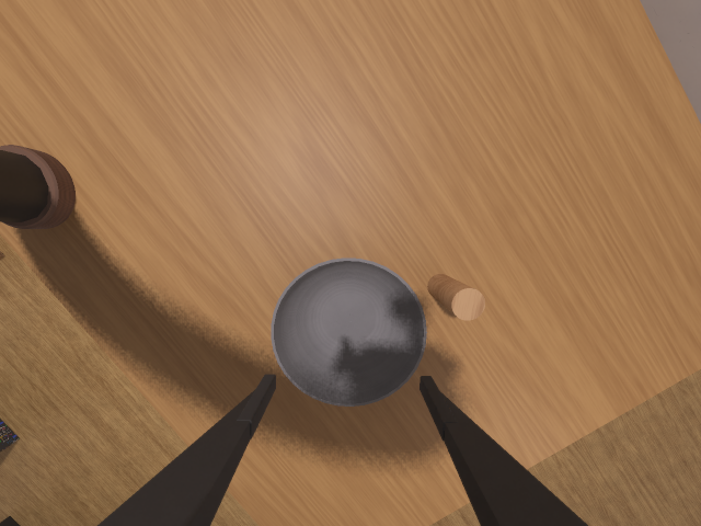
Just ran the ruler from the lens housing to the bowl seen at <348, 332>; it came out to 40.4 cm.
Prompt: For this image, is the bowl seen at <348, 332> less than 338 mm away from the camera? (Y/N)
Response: N

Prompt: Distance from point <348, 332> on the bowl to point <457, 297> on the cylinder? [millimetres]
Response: 183

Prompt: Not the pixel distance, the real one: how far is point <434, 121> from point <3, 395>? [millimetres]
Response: 2737

